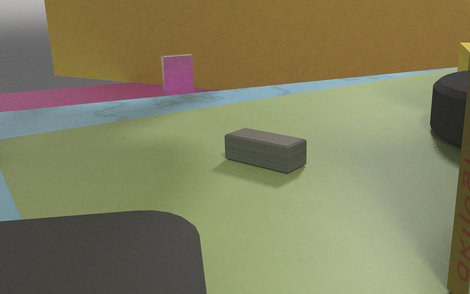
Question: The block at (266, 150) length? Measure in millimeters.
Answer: 49 millimetres

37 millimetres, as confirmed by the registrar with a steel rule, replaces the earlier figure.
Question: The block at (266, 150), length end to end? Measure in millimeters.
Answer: 37 millimetres

